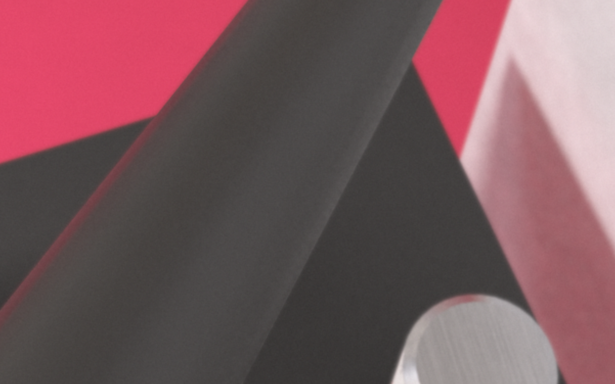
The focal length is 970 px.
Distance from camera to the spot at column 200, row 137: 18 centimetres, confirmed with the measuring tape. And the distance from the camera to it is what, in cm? 18
